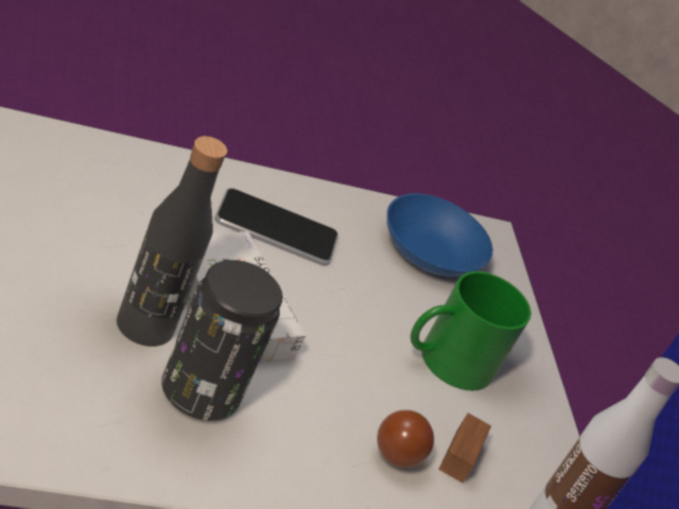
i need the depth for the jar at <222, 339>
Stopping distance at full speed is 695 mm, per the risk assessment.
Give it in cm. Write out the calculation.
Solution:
Real size ~ 15.8 cm
Opposite edges: (192, 417), (253, 264)
Apparent size = sqrt((253 - 192)**2 + (417 - 264)**2) = 165 px
Focal length ~ 1280 px
Distance from the camera = focal length * real size / apparent size = 1280 * 15.8 / 165 = 122.6 cm
